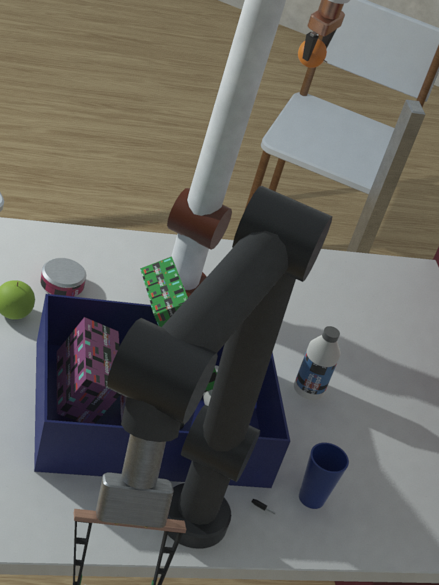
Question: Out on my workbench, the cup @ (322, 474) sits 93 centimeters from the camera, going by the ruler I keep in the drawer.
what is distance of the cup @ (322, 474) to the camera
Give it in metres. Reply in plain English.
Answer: From what you told me, 0.93 m.

